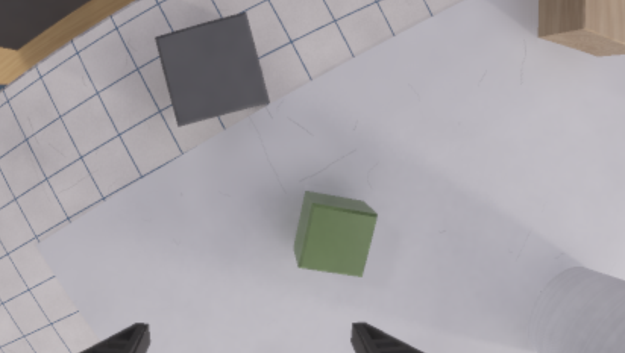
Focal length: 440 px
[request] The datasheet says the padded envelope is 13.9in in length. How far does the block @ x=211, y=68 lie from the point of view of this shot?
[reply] Estimated at 5.9in.
